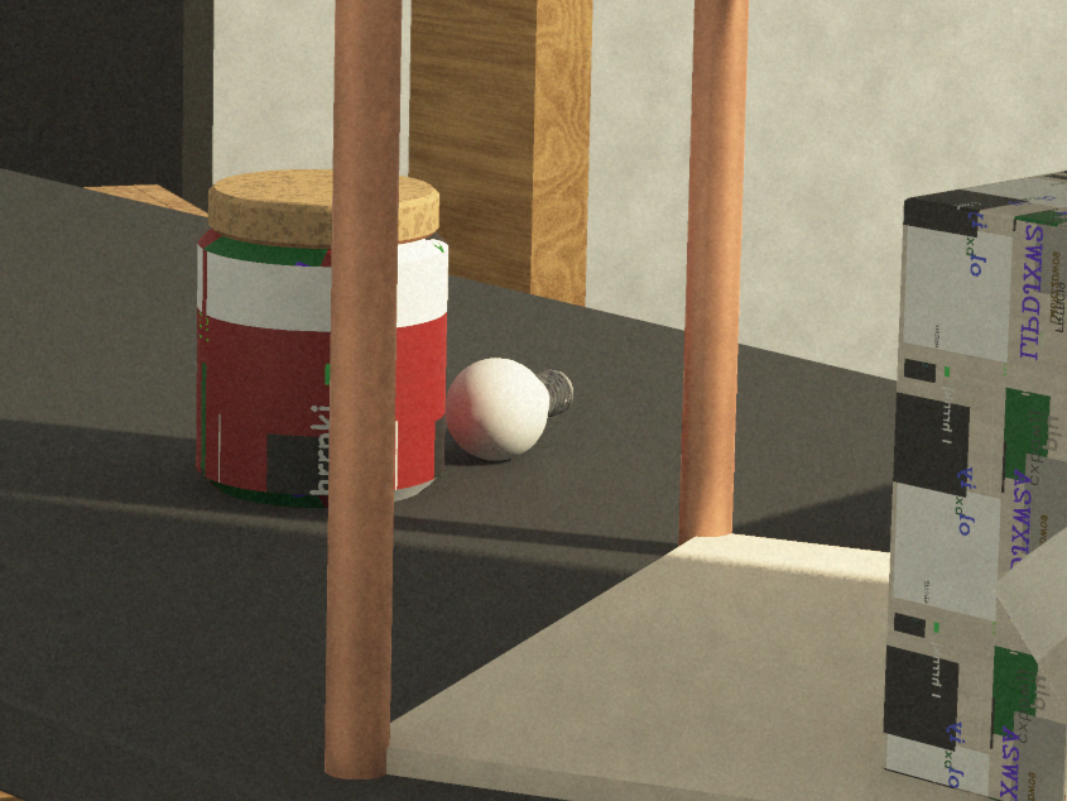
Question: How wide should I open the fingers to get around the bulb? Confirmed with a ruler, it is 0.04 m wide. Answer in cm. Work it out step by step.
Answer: Actual size = 4.0 cm (from the question)
Answer: 4.0 cm
